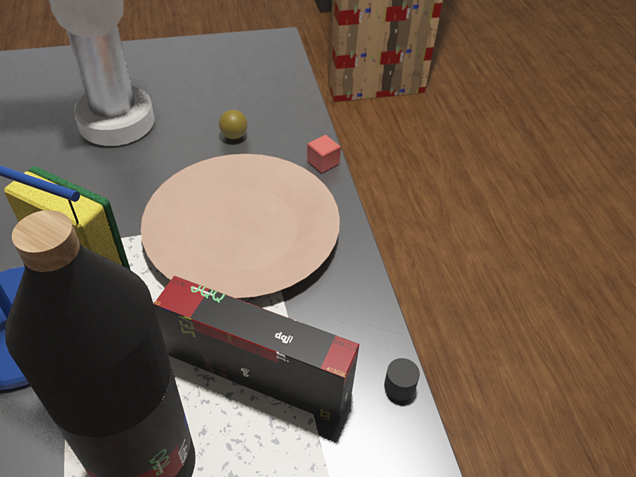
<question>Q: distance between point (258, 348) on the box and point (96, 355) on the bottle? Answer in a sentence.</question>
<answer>The segment joining point (258, 348) on the box and point (96, 355) on the bottle has a length of 0.206 m.</answer>
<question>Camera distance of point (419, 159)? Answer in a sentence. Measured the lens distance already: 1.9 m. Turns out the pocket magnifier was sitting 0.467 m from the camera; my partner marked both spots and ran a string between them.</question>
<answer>The depth of point (419, 159) is 1.9 m.</answer>
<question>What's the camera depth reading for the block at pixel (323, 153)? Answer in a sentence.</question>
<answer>The block at pixel (323, 153) is at a depth of 0.8 m.</answer>
